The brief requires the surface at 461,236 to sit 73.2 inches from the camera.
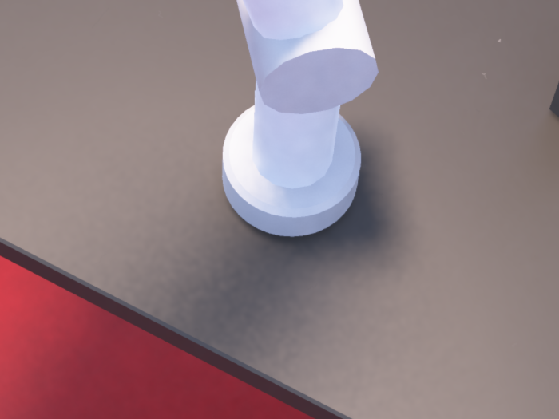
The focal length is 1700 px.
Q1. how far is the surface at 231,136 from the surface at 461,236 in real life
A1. 6.3 inches

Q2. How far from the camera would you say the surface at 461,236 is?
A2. 43 inches

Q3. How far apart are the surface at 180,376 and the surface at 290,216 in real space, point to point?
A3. 34.1 inches

